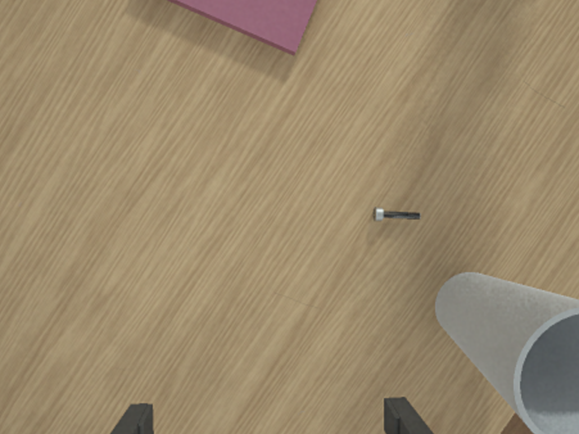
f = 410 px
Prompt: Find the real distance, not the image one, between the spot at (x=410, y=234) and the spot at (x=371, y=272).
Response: ~3.7 cm

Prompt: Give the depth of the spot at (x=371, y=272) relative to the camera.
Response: About 28.3 cm from the camera.

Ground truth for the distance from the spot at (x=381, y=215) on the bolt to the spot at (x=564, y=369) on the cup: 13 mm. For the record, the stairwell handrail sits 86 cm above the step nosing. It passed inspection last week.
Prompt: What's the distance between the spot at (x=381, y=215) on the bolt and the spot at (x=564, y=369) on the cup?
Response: It looks closer to 13 cm, so I'd double-check that 13 mm.

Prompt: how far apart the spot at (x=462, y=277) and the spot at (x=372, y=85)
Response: I get 14.1 cm.

